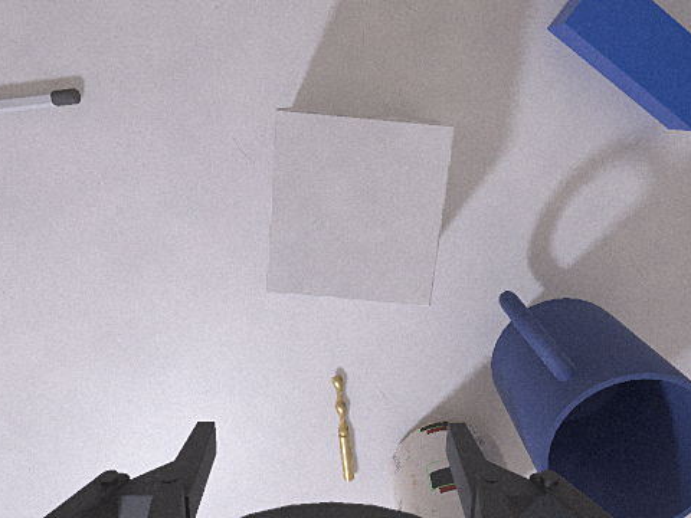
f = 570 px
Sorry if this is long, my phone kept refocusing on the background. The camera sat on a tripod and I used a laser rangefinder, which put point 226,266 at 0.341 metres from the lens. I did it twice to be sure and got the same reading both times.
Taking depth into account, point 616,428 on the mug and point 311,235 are 0.218 metres apart.
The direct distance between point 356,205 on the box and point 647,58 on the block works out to 0.164 metres.
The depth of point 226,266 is 0.341 metres.
